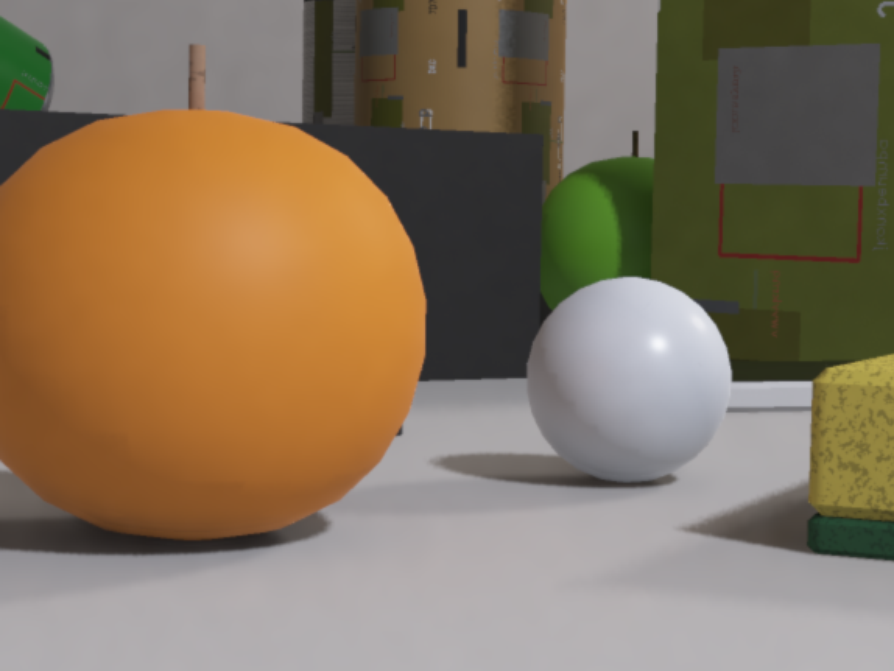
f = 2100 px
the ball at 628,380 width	4 cm.
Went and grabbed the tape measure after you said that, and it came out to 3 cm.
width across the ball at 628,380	3 cm.
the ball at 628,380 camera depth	30 cm.
